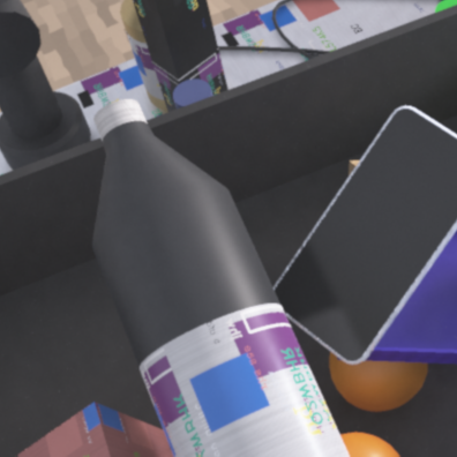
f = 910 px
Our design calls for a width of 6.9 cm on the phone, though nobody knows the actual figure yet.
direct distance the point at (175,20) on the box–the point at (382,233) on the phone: 23.8 cm
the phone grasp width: 7.5 cm
